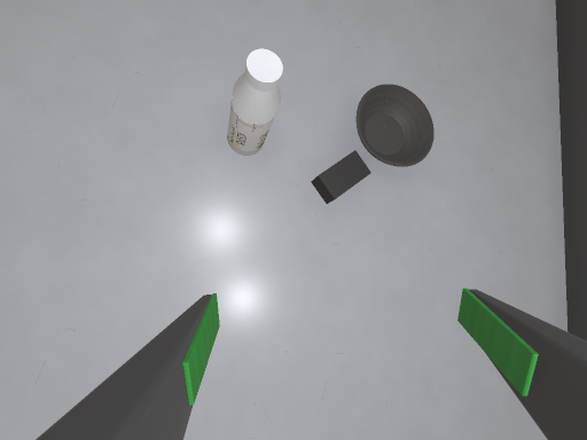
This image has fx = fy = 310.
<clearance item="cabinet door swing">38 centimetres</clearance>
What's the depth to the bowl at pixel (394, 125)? Approximately 44.7 centimetres
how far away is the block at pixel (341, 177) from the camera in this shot Approximately 38.4 centimetres
